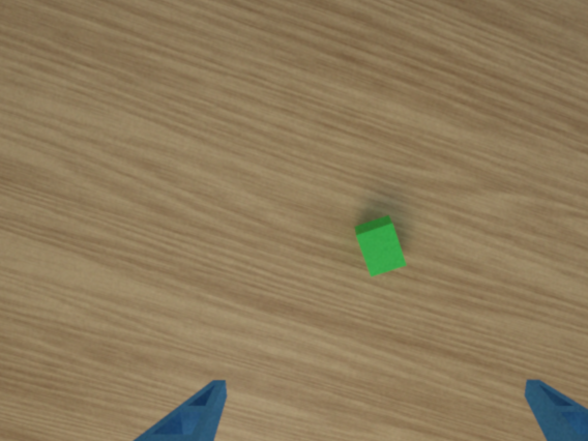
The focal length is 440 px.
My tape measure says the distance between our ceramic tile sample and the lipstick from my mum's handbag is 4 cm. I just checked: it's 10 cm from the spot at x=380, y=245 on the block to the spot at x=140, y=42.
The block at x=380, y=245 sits 15 cm from the camera.
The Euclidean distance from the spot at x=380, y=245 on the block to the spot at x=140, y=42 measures 10 cm.
